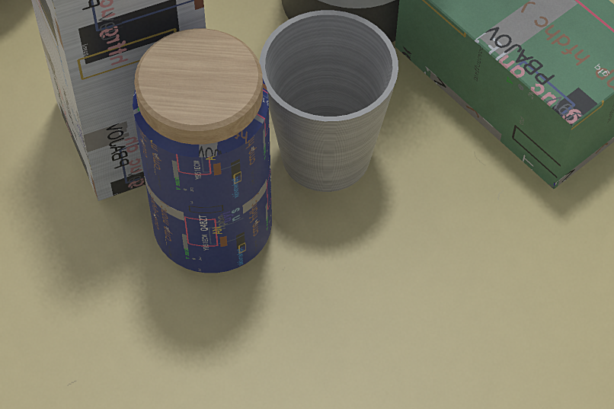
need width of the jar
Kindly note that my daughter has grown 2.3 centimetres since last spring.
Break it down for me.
Distance ≈ 69.6 cm
Opposite edges: (141, 161), (269, 140)
Size in pixels = sqrt((269 - 141)^2 + (161 - 140)^2) = 130 px
Focal length ≈ 1420 px
Actual size = distance * size in pixels / focal length = 69.6 * 130 / 1420 = 6.4 cm
